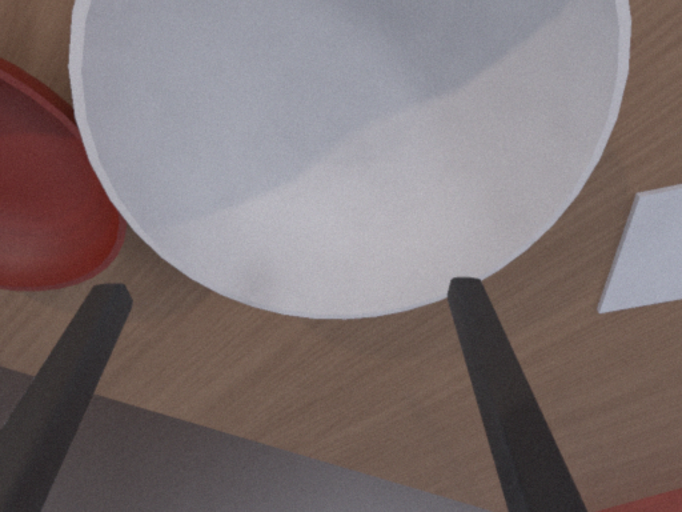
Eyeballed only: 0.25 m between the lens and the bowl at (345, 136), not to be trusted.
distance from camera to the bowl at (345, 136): 0.187 m.
